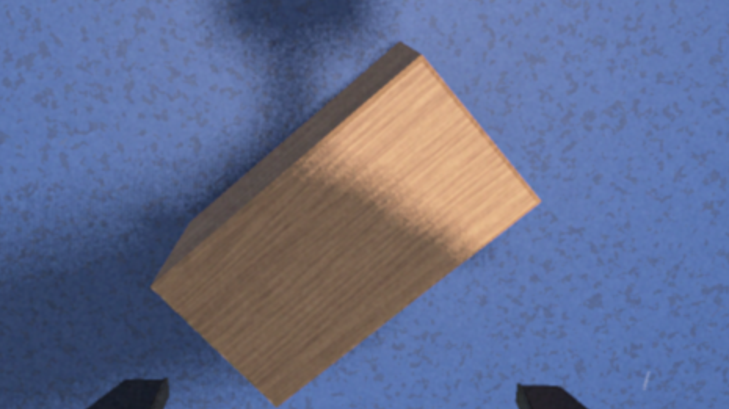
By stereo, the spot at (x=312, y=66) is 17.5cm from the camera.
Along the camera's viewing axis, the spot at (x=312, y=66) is 17.5cm out.
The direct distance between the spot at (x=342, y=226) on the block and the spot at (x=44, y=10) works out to 9.9cm.
